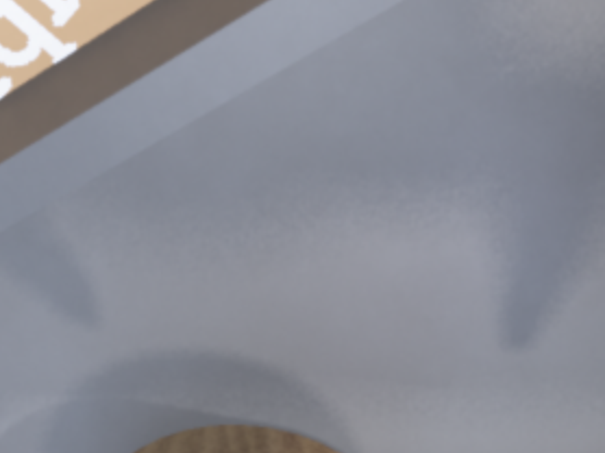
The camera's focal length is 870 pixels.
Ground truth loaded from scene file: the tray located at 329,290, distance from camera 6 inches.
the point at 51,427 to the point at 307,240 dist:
3 inches
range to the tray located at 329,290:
6 inches
